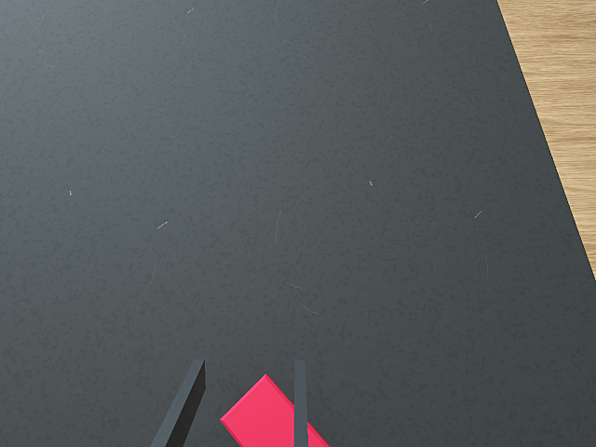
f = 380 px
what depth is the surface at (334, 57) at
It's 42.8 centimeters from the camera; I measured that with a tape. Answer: 42.8 centimeters
